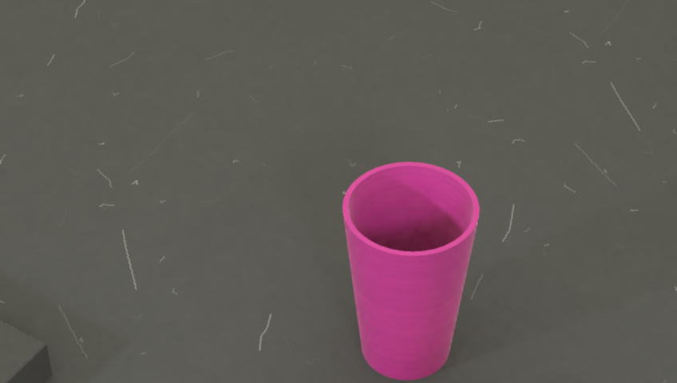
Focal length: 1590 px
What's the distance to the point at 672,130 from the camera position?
104.8 cm
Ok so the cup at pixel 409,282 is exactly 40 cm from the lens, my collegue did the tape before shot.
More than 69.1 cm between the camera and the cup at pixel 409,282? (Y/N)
N
